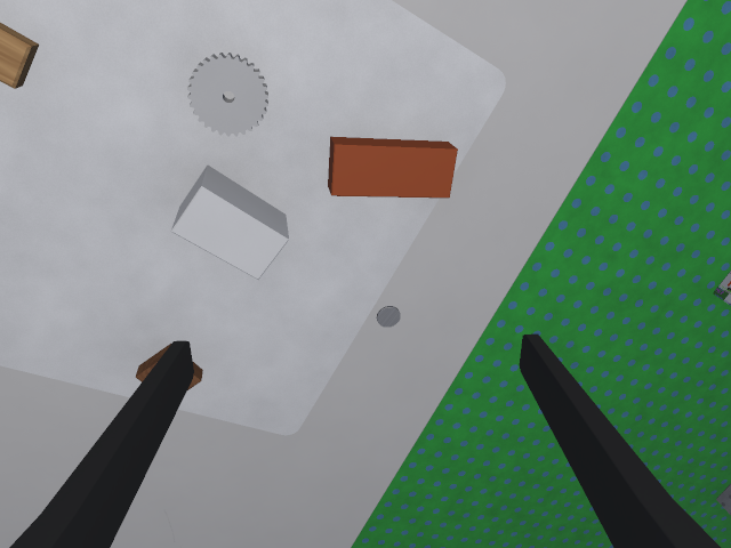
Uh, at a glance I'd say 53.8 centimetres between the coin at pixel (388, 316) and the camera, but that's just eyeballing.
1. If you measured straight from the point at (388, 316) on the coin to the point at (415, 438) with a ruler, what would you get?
Around 14 centimetres
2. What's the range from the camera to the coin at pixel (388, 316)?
Around 39.2 centimetres
